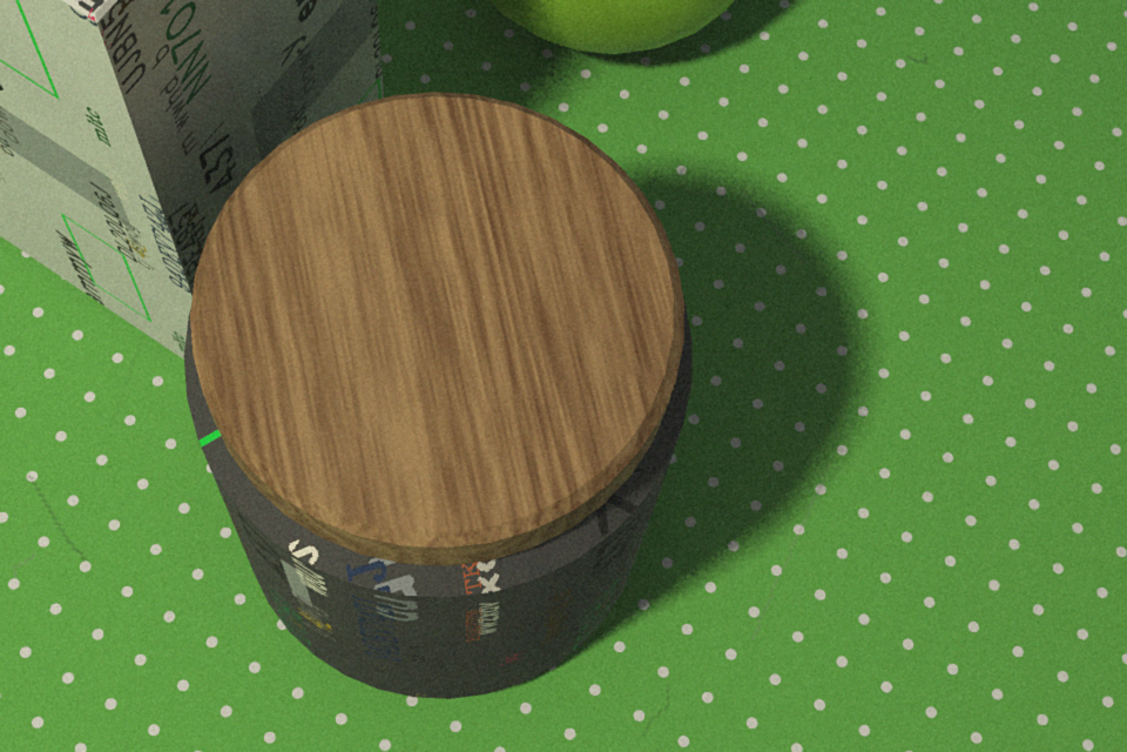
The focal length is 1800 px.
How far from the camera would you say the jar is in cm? 29.1 centimetres
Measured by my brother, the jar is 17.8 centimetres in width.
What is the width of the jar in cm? 17.8 centimetres
